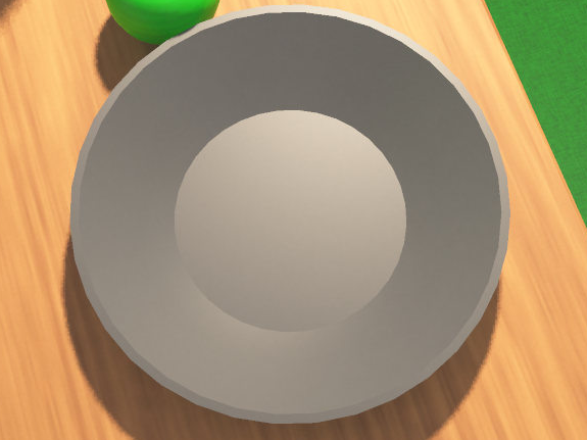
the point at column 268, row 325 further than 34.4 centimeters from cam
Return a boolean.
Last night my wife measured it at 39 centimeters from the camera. true
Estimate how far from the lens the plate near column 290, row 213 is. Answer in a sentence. Along the camera's viewing axis, the plate near column 290, row 213 is 40.4 centimeters out.
